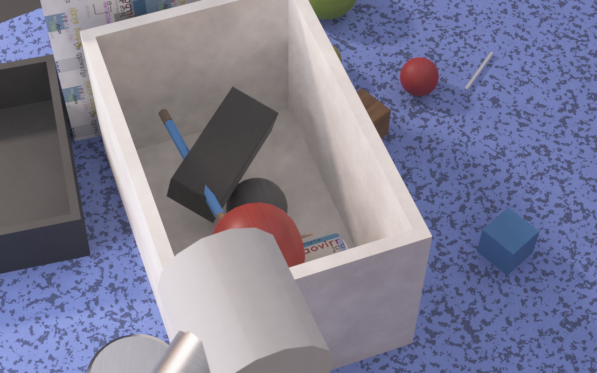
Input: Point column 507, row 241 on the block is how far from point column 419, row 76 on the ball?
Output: About 20.9 cm, straight-line.
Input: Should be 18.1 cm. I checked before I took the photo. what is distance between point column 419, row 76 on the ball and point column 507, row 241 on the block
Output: Straight line: 18.1 cm.
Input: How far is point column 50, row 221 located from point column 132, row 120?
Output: Straight line: 12.1 cm.
